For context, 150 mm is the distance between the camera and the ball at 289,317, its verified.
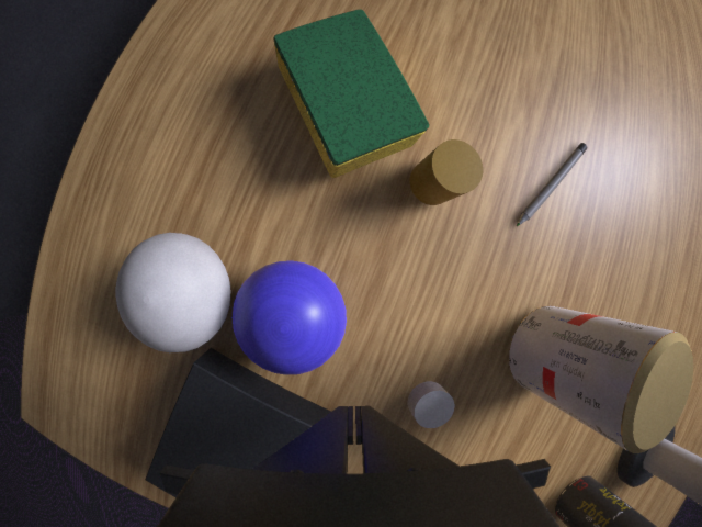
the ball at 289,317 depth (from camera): 150 mm.
